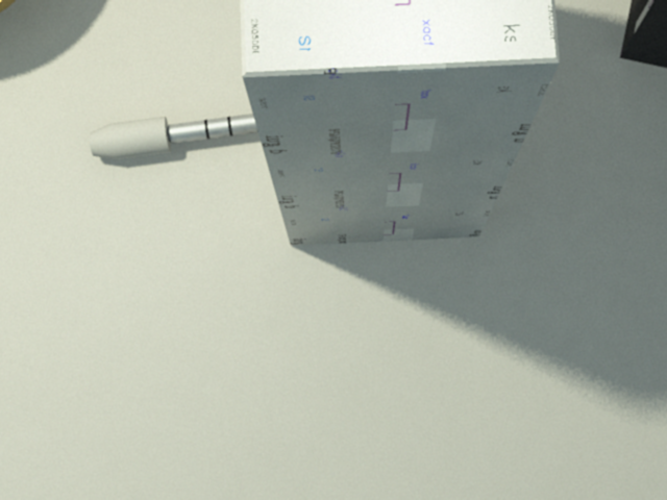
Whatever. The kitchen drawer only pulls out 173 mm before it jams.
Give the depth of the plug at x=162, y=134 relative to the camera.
398 mm.
